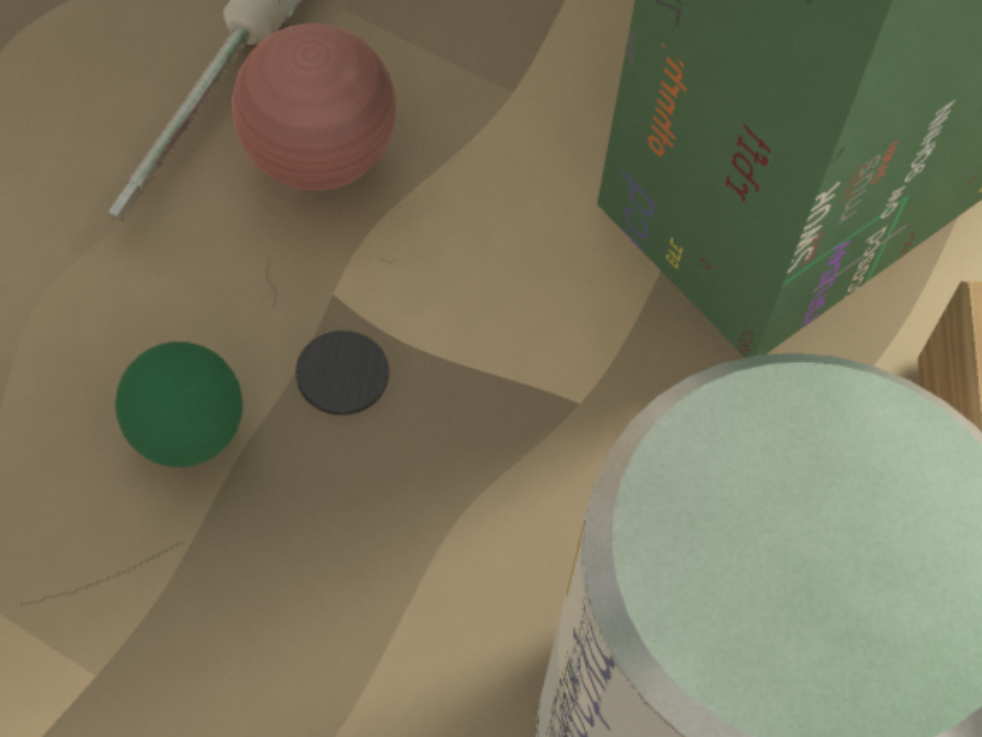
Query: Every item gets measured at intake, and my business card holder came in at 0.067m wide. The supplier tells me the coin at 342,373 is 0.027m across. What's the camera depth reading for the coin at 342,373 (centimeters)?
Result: 50.9 centimetres
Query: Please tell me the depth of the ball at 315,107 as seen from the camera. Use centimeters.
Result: 50.1 centimetres
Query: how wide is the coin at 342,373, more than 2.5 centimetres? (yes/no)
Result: yes
